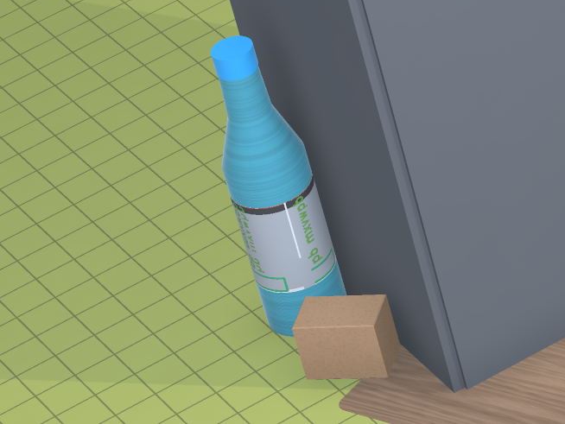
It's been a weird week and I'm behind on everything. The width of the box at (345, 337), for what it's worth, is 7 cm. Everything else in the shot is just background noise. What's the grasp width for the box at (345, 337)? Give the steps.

Actual span ≈ 7.0 cm (your figure)
There's nothing to calculate: the width is 7.0 cm.
